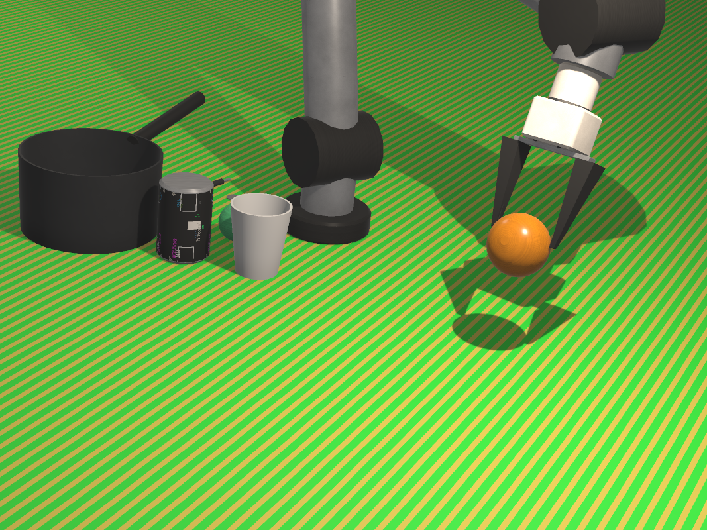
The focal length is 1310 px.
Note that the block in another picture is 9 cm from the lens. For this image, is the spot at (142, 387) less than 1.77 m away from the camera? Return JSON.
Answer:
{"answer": true}
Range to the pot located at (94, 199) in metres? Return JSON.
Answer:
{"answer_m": 1.76}
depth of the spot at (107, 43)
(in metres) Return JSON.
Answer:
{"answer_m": 2.78}
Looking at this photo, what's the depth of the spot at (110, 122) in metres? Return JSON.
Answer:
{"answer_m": 2.31}
